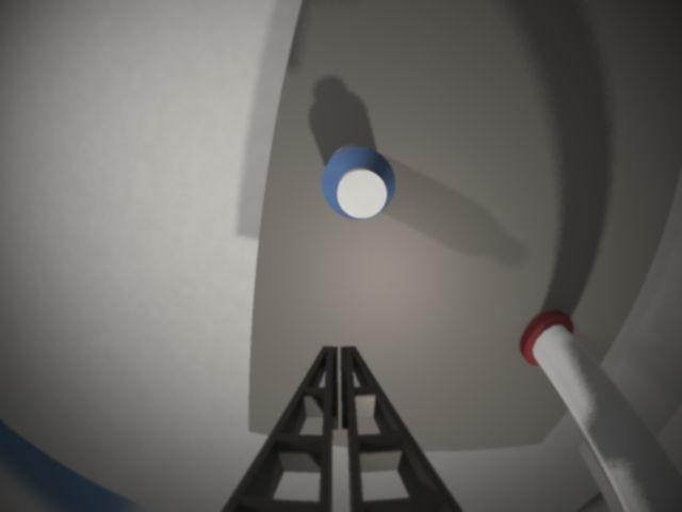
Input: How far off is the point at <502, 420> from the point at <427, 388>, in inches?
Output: 7.8
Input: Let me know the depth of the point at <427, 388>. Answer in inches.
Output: 16.7
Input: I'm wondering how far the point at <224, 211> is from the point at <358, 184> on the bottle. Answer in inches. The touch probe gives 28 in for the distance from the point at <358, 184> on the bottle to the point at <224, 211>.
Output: 28
